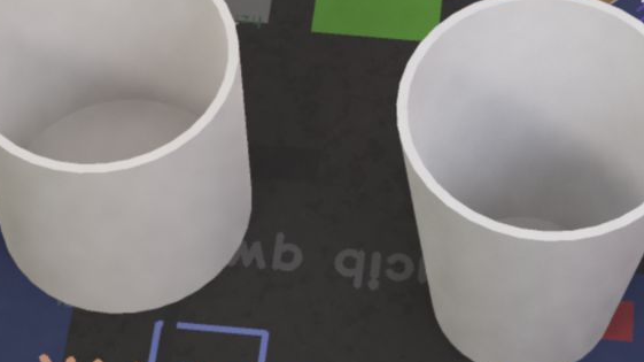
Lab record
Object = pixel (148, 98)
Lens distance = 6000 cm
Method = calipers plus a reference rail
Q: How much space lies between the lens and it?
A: That 6000 cm doesn't fit this picture. I'd estimate 74.5 cm.
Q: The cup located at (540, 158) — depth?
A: 69.1 cm.
